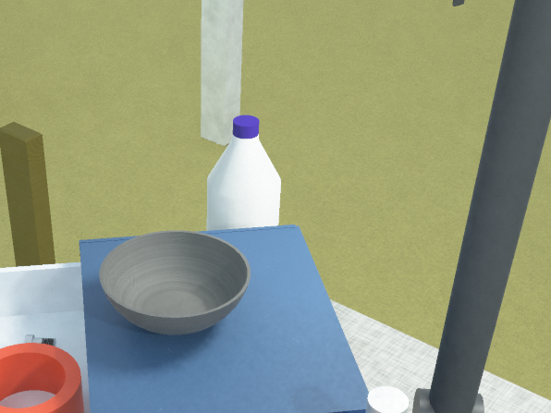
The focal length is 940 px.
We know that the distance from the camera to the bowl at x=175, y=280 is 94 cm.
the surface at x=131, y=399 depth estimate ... 79.9 cm
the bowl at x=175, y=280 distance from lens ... 94 cm
